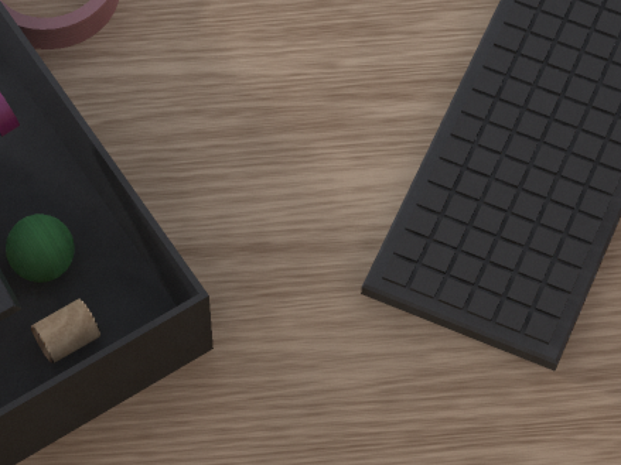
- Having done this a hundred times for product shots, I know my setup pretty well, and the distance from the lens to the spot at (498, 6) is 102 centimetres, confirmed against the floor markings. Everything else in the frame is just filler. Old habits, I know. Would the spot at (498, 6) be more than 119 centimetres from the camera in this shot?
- no
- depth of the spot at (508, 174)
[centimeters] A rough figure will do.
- about 97 centimetres
